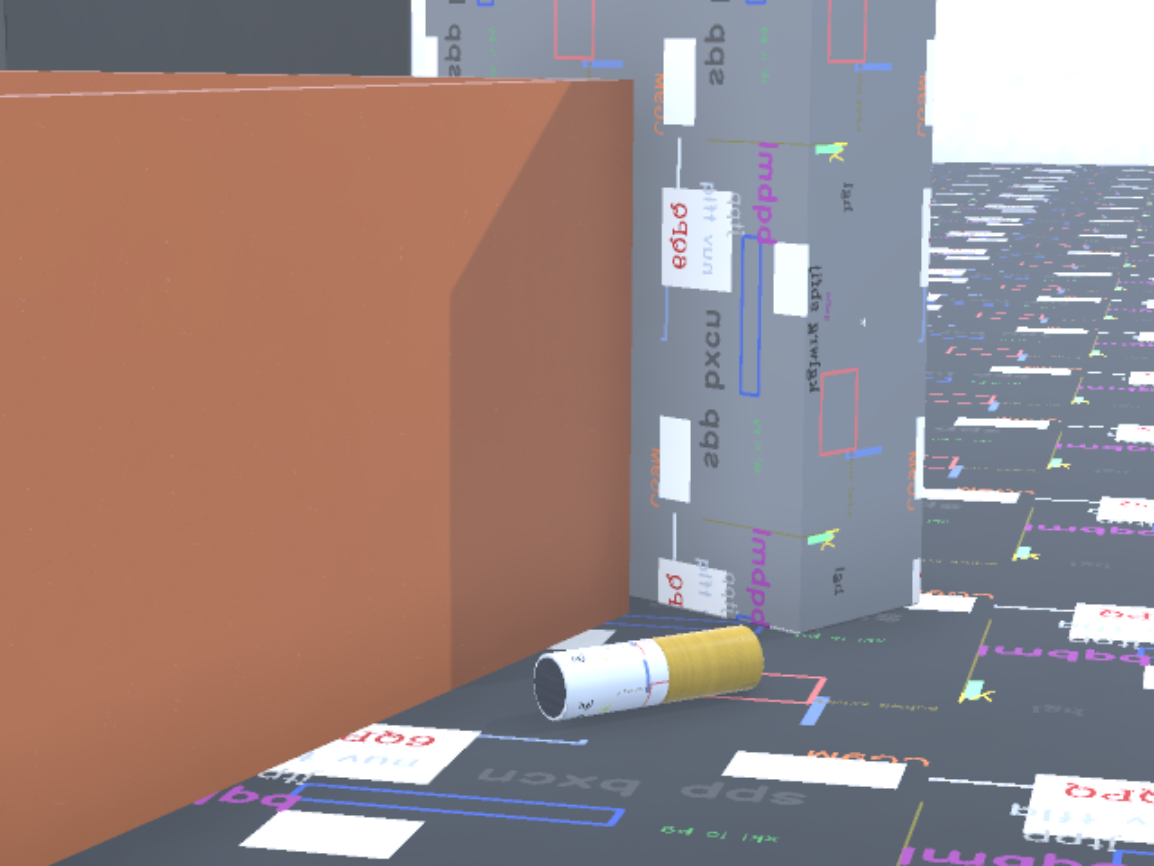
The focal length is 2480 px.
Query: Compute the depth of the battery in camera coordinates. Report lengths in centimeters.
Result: about 67.6cm
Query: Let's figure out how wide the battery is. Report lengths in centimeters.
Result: about 1.7cm
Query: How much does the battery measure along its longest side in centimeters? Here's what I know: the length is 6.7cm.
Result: 6.7cm
